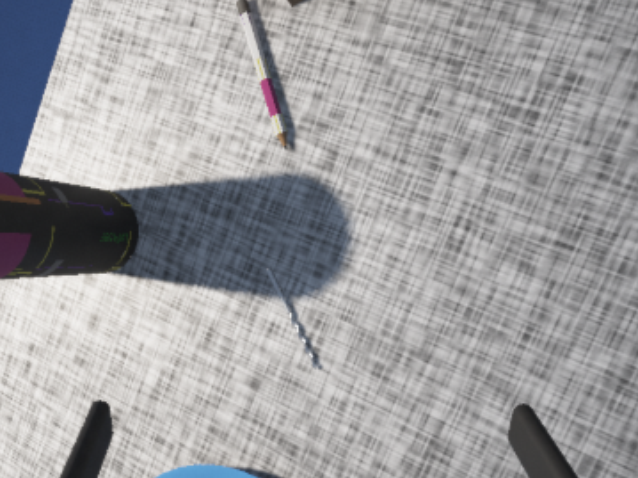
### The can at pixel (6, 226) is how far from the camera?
24.4 centimeters

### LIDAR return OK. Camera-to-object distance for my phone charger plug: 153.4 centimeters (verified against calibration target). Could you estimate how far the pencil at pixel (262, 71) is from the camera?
33.5 centimeters

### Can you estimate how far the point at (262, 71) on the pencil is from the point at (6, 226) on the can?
16.5 centimeters

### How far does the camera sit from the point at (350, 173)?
32.8 centimeters

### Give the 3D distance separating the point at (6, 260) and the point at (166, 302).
11.6 centimeters

